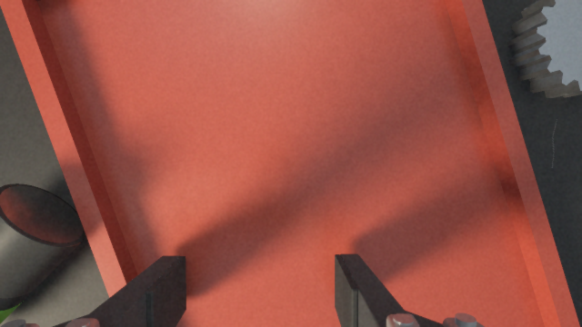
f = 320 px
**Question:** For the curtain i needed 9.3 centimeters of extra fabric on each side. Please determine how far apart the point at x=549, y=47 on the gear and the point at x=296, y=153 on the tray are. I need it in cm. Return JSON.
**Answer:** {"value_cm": 10.9}

